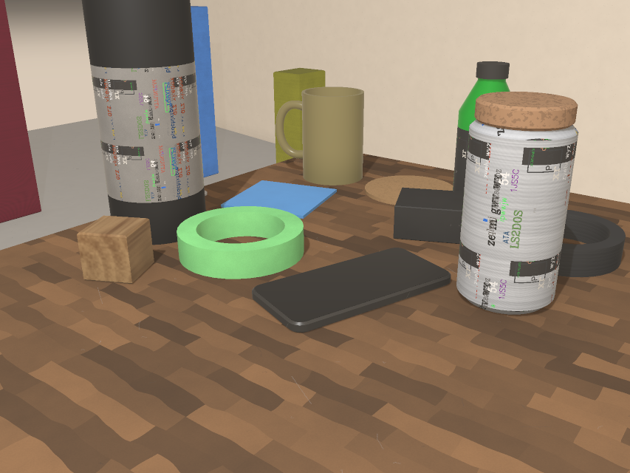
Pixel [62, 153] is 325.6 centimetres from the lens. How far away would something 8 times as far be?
2604.8 centimetres.

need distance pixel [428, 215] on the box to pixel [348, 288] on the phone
10.1 centimetres.

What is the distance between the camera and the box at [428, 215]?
42.4 centimetres.

